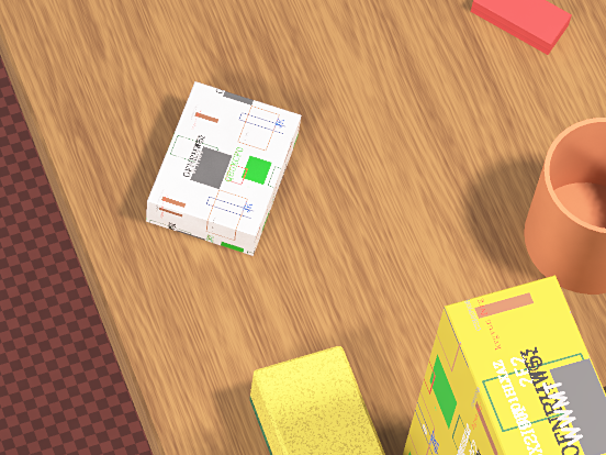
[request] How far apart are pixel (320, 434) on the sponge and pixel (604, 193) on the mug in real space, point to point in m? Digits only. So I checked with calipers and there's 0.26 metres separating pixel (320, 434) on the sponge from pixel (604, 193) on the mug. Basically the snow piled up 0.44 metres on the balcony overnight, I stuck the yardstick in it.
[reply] 0.26
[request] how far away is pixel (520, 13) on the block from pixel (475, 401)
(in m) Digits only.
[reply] 0.4
